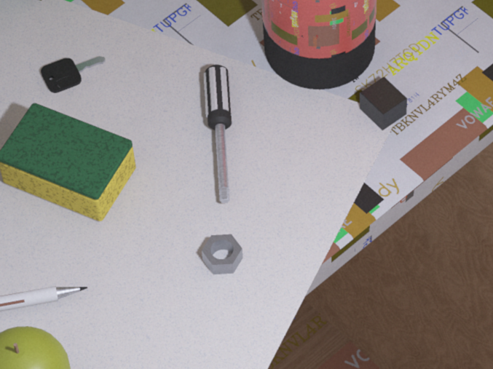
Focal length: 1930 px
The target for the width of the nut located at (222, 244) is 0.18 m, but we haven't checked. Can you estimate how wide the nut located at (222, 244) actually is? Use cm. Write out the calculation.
Distance from the camera: about 140.0 cm
Opposite edges: (202, 255), (242, 252)
Apparent size = sqrt((242 - 202)^2 + (255 - 252)^2) = 40 px
Real size = distance from the camera * apparent size / focal length = 140.0 * 40 / 1930 = 2.9 cm
